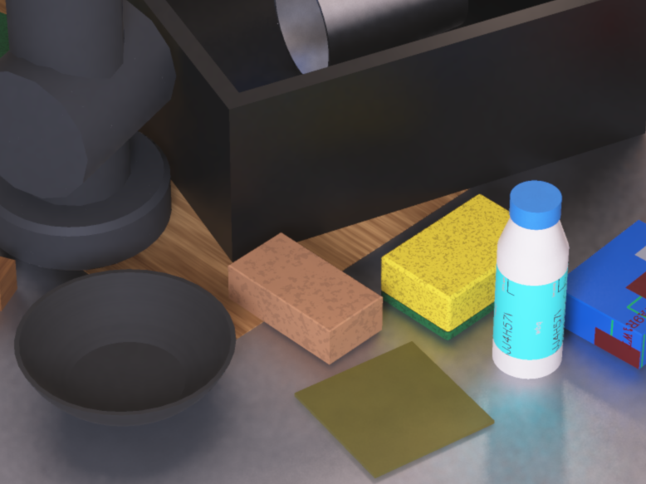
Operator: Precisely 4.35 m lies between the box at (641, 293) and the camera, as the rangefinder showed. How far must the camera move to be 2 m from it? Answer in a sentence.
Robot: It works out to 2.35 m.
